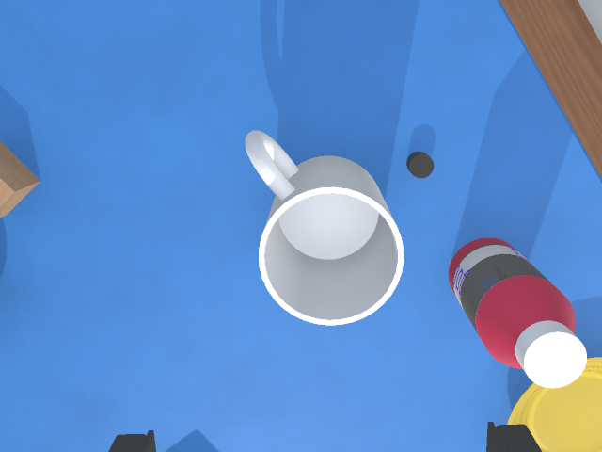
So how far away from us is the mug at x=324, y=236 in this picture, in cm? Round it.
I'd estimate 40 cm.
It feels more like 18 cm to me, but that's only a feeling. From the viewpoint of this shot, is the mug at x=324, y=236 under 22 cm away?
No
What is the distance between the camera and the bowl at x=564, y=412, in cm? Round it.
Its depth is about 43 cm.
